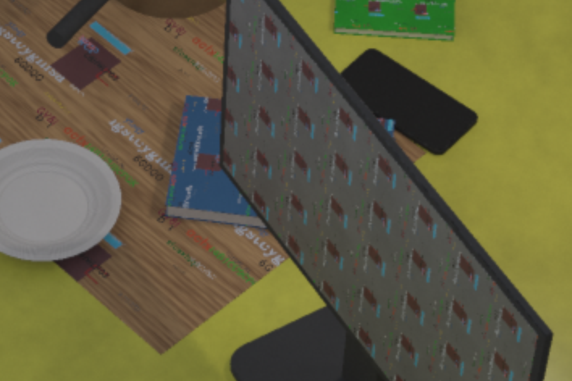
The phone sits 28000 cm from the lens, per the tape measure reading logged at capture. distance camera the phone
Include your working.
28000 cm can't be right, so I'll go by the picture.
True size ≈ 14.9 cm
Opposite edges: (349, 65), (460, 137)
Apparent size = √((460 − 349)² + (137 − 65)²) = 132 px
Focal length ≈ 2850 px
Depth = focal length × true size / apparent size = 2850 × 14.9 / 132 = 321.7 cm
